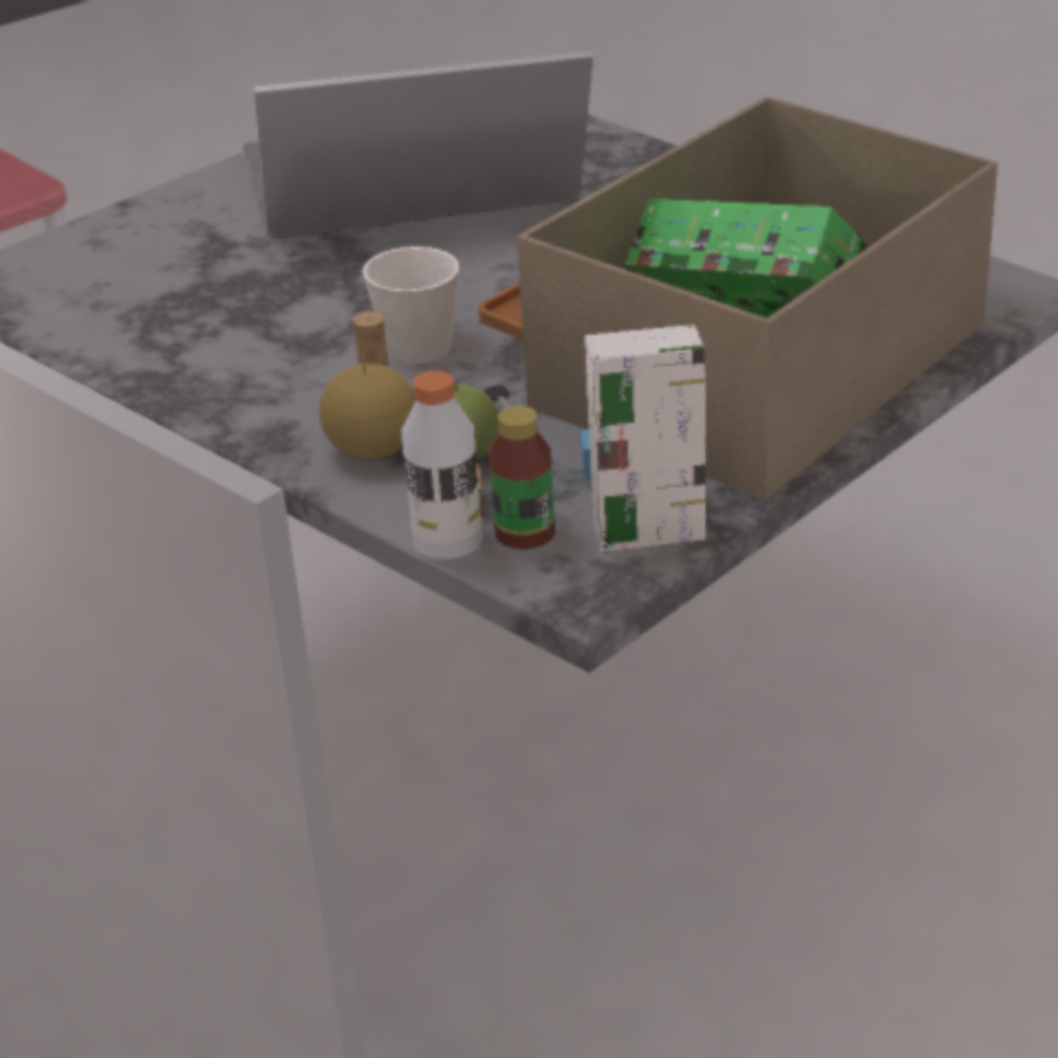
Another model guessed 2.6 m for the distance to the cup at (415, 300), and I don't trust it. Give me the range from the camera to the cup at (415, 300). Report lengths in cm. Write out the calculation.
Physical size ≈ 7.3 cm
Opposite edges: (373, 305), (455, 305)
Size in the image = 455 - 373 = 82 px
Focal length ≈ 2020 px
Depth = focal length · physical size / size in the image = 2020 · 7.3 / 82 = 179.8 cm
